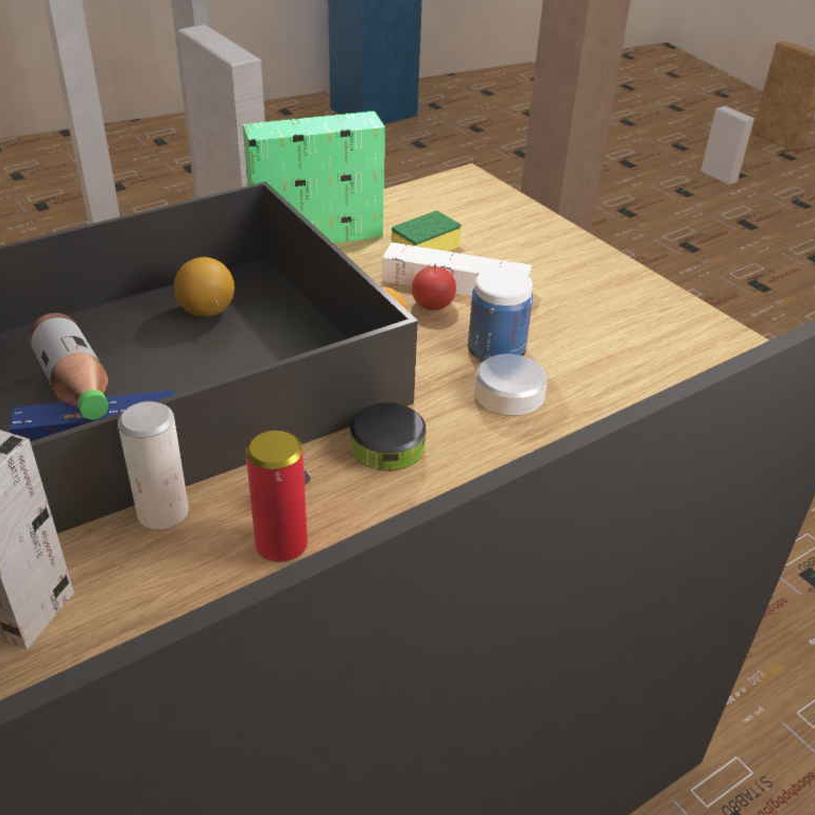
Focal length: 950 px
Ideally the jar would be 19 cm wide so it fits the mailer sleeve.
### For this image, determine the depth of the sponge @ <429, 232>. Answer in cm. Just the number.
138.5

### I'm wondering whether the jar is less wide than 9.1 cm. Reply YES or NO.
YES

